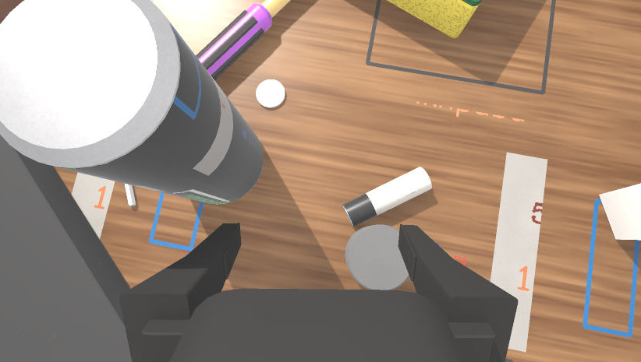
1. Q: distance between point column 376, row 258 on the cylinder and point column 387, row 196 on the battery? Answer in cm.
3.8 cm
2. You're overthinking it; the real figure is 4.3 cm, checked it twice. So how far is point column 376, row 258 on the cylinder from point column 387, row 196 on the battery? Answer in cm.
4.3 cm
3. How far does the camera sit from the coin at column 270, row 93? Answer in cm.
26.4 cm
